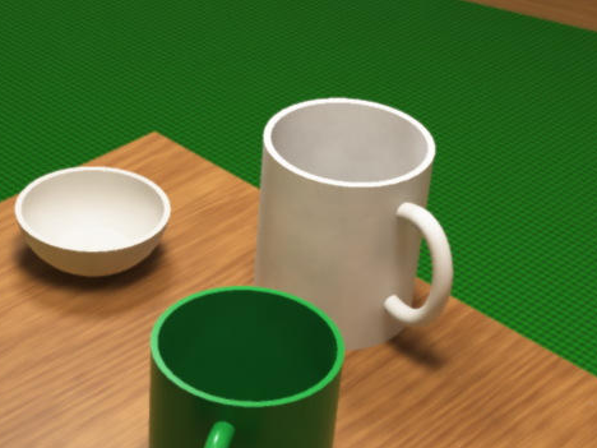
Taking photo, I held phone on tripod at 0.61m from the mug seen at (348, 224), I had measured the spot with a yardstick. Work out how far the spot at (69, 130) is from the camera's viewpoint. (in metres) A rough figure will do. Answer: The camera is 1.77m from the spot at (69, 130).
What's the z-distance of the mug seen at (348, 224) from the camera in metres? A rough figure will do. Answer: The depth is 0.61m.
